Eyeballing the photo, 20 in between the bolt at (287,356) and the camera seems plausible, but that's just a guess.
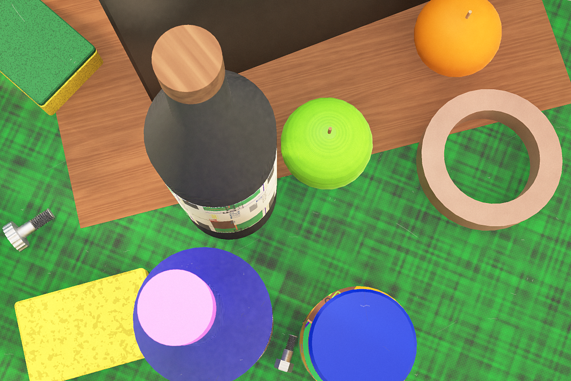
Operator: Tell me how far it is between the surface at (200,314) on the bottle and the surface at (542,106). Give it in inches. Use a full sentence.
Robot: The segment joining the surface at (200,314) on the bottle and the surface at (542,106) has a length of 17 in.
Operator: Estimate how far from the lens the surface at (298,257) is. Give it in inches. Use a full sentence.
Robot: The depth of the surface at (298,257) is 24 in.
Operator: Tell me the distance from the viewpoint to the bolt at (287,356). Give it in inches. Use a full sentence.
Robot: The bolt at (287,356) is at a depth of 23 in.
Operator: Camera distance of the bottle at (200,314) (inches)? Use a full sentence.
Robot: The bottle at (200,314) has a depth from the camera of 11.9 in.
